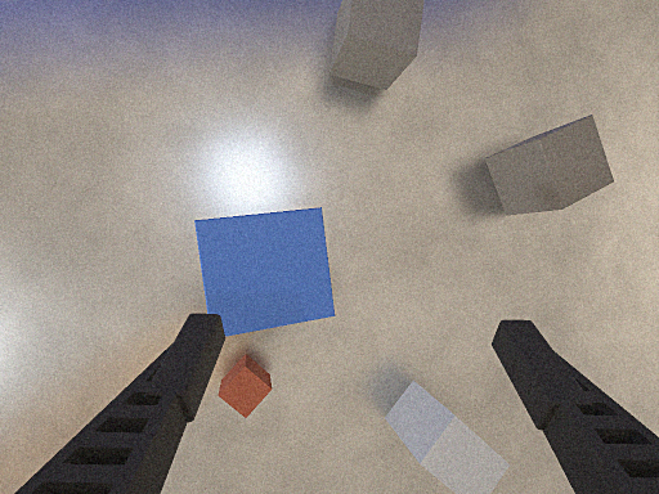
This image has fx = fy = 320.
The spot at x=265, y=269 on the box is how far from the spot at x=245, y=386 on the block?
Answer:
~3.5 inches
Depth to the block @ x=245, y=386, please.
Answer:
~8.5 inches
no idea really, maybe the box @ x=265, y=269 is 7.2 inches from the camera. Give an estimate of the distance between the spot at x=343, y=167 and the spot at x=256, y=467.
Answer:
~9.6 inches
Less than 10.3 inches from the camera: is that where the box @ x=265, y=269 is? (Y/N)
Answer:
Y
